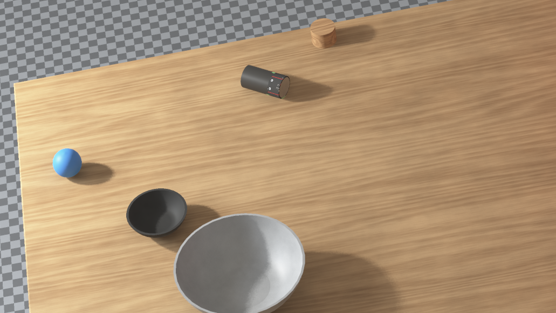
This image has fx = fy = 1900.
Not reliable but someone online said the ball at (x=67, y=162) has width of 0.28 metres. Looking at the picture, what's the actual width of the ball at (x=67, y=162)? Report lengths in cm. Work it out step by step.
Distance ≈ 258.2 cm
Endpoints: (53, 162), (81, 162)
Apparent size = 81 − 53 = 28 px
True size = distance × apparent size / focal length = 258.2 × 28 / 1900 = 3.8 cm
